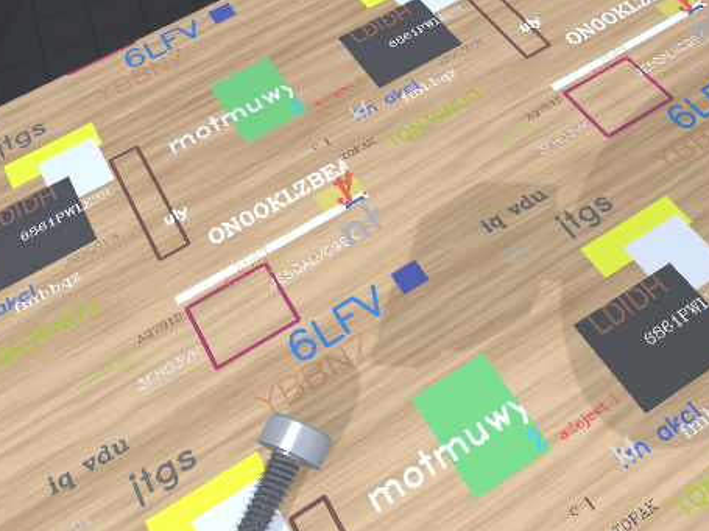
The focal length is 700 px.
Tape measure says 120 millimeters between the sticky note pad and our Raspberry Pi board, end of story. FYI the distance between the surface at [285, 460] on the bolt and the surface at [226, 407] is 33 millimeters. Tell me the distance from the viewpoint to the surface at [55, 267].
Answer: It's 255 millimeters away.
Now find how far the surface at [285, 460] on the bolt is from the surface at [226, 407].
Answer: You said it's 33 millimeters.
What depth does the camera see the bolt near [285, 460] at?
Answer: It's 192 millimeters away.
